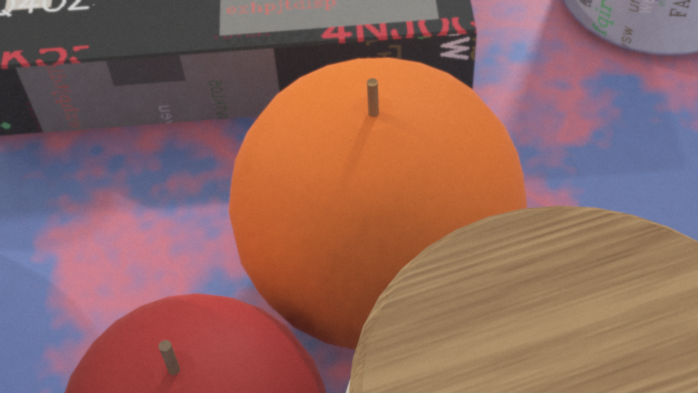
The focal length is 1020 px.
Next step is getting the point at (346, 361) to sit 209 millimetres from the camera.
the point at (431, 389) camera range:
140 millimetres
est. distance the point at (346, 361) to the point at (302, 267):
51 millimetres
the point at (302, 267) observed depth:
232 millimetres
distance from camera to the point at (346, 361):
273 millimetres
